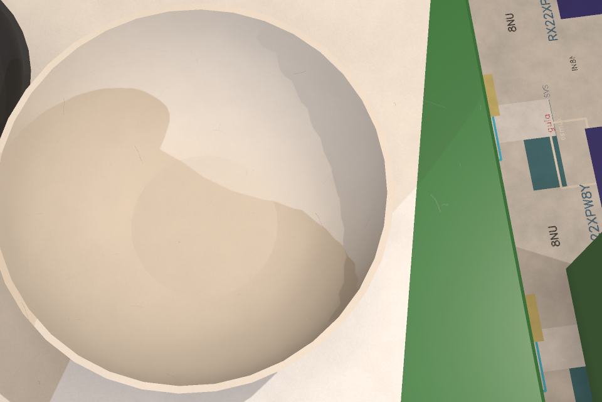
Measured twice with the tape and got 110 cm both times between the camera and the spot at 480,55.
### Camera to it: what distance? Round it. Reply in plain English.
The stated value is 110 cm.

